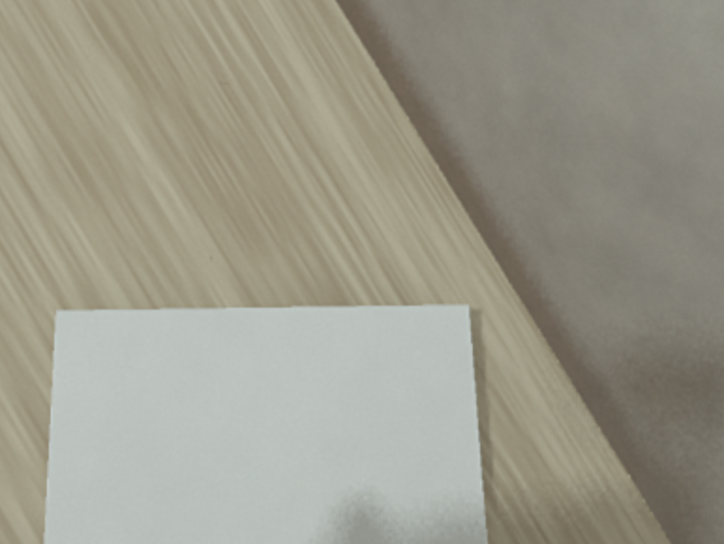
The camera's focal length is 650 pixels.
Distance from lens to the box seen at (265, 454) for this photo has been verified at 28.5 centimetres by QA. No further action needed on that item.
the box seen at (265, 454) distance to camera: 28.5 centimetres
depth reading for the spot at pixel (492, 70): 51.8 centimetres
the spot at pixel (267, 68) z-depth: 33.9 centimetres
